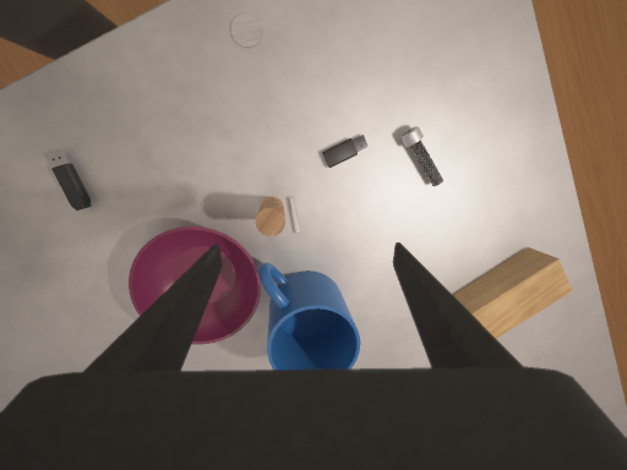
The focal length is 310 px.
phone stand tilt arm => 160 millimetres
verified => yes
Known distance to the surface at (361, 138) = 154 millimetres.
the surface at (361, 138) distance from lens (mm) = 154
